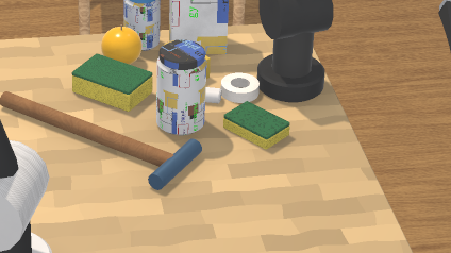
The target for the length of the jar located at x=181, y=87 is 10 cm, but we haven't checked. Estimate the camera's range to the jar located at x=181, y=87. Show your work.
Physical size ~ 14.7 cm
Opposite edges: (181, 39), (181, 134)
Size in the image = 134 - 39 = 95 px
Focal length ~ 1320 px
Distance = focal length * physical size / size in the image = 1320 * 14.7 / 95 = 204.3 cm
